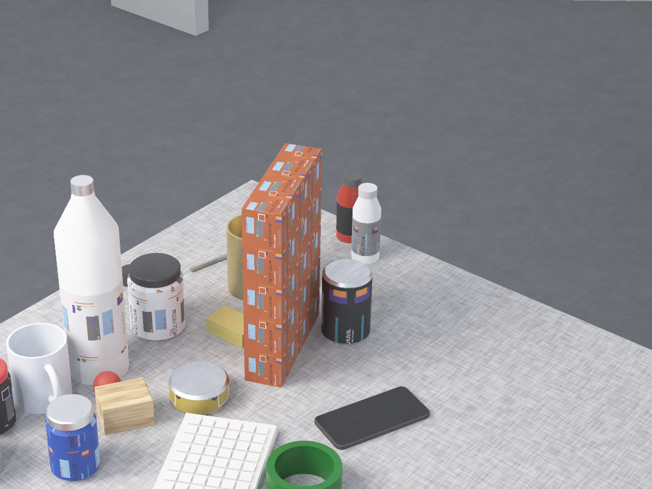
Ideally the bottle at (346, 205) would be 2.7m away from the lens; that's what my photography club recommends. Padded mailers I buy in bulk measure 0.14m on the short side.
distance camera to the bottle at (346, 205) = 2.23m
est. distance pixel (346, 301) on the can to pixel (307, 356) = 0.1m
